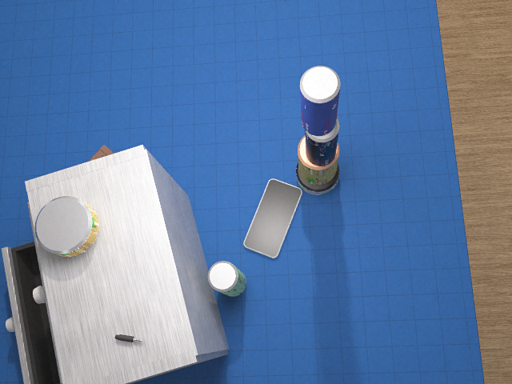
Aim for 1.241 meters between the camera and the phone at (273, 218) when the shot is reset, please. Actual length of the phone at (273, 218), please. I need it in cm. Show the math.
Depth: about 110.1 cm
Endpoints: (259, 252), (287, 183)
Apparent span = sqrt((287 - 259)^2 + (252 - 183)^2) = 74 px
Focal length: about 560 px
Physical span = depth * apparent span / focal length = 110.1 * 74 / 560 = 14.5 cm
